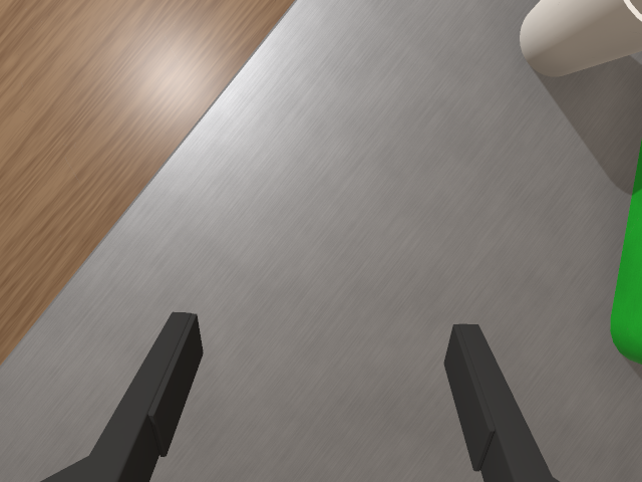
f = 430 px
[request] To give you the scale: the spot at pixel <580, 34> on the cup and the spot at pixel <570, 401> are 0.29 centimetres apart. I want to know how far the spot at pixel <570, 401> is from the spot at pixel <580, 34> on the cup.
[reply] That 0.29 centimetres doesn't fit this picture. I'd estimate 27.5 centimetres.
